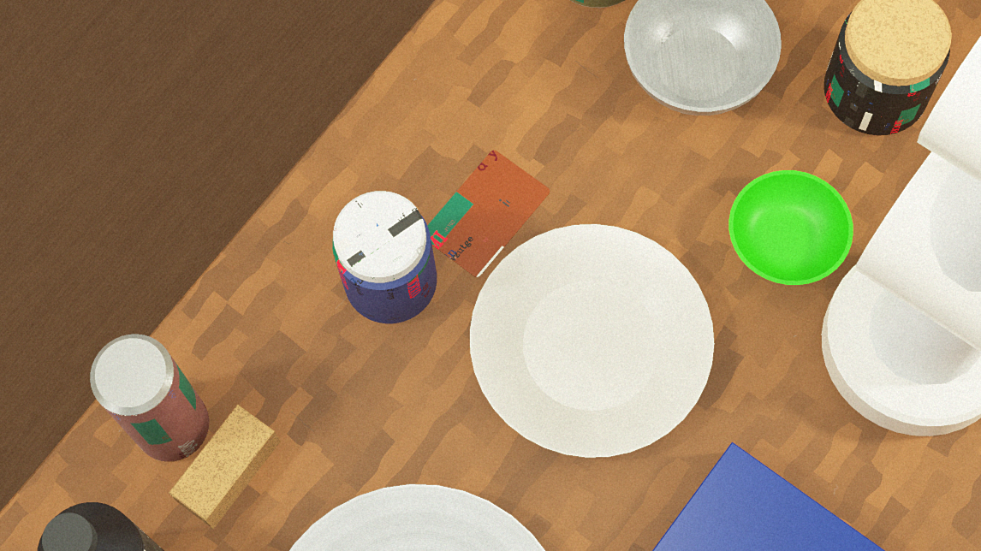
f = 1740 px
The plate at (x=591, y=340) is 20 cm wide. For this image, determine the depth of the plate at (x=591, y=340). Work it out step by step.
Actual size = 20.0 cm (from the question)
Edges: (470, 340), (713, 340)
Size in pixels = 713 - 470 = 243 px
Distance = focal length * actual size / size in pixels = 1740 * 20.0 / 243 = 143.2 cm
